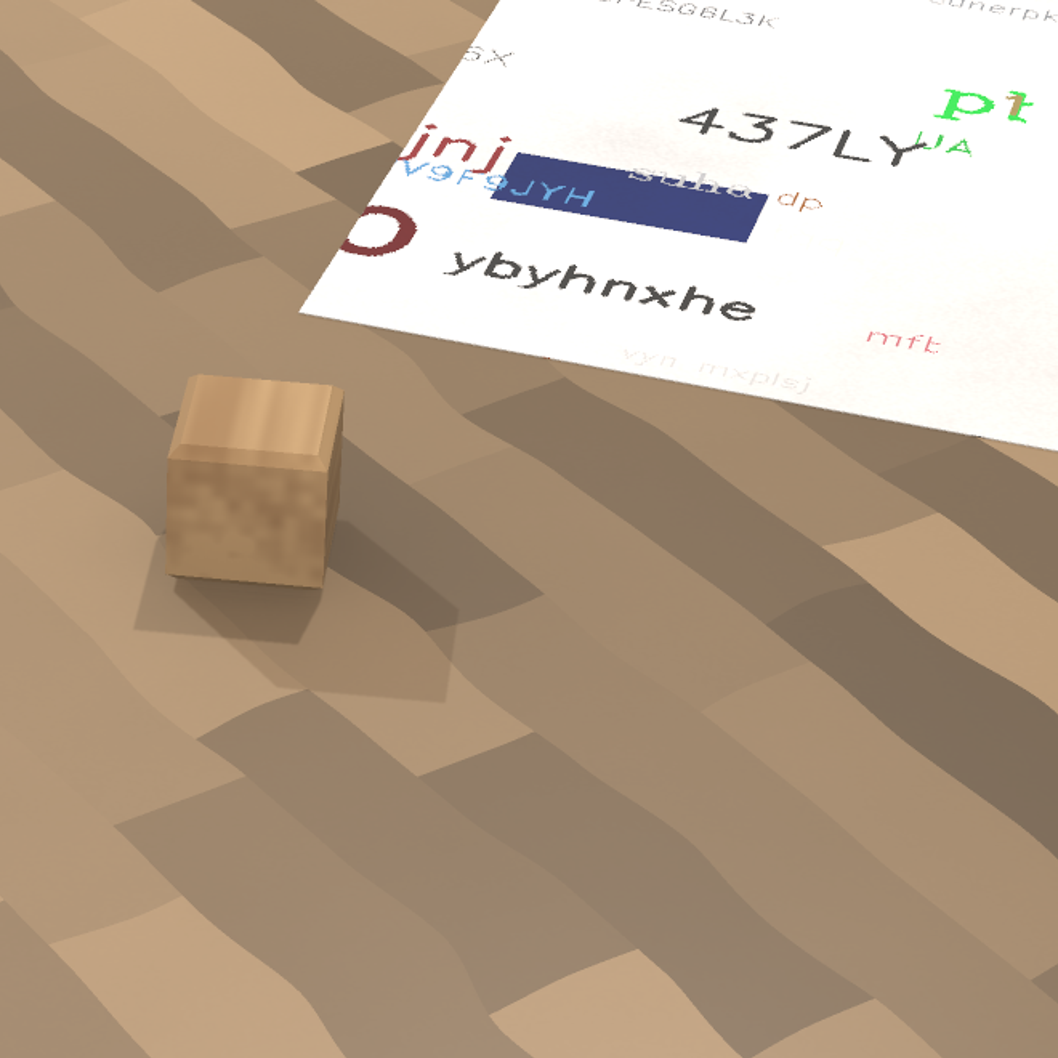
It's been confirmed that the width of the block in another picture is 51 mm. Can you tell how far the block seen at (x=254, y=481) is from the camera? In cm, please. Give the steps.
True size: about 2.1 cm
Edge pixels: (167, 474), (338, 489)
Size in pixels = sqrt((338 - 167)^2 + (489 - 474)^2) = 172 px
Focal length: about 4250 px
Depth = focal length * true size / size in pixels = 4250 * 2.1 / 172 = 51.9 cm
